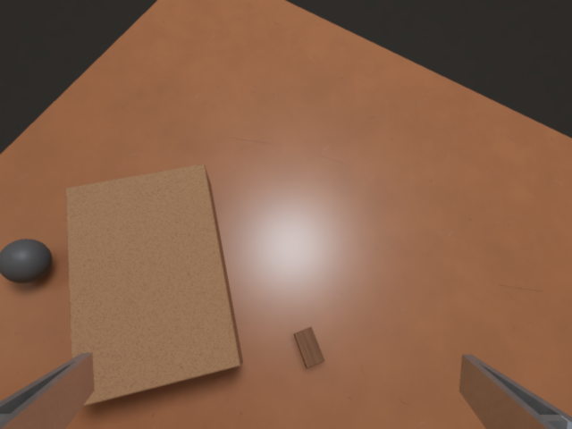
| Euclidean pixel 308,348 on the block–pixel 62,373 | 278 mm. |
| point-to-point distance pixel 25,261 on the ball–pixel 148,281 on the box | 119 mm. |
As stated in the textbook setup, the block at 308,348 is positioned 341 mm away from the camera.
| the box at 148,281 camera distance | 314 mm. |
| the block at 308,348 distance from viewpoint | 341 mm. |
